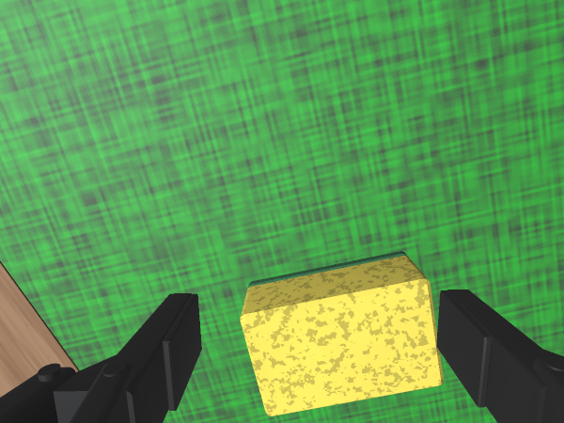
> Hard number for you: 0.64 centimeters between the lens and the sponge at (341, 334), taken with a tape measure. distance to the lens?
0.64 centimeters can't be right. It looks like about 17 centimeters.
